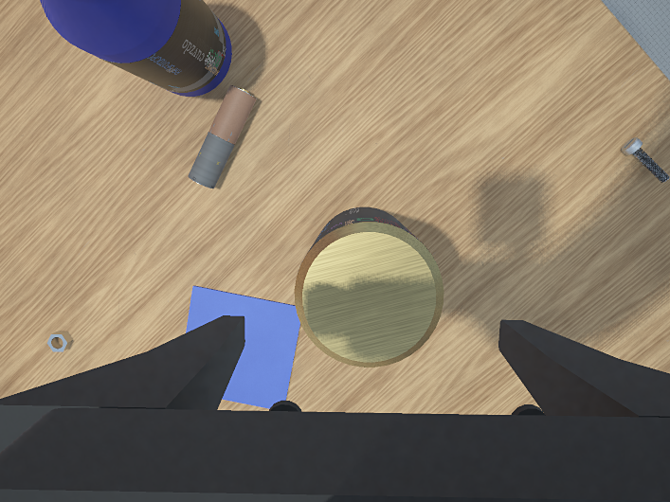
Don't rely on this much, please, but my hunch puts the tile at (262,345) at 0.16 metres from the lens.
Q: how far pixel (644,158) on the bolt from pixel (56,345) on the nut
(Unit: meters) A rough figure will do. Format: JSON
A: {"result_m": 0.42}
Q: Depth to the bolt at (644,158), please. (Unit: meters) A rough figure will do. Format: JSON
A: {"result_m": 0.31}
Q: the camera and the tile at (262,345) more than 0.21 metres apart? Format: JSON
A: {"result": true}
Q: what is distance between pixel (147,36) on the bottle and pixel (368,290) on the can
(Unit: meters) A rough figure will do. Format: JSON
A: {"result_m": 0.15}
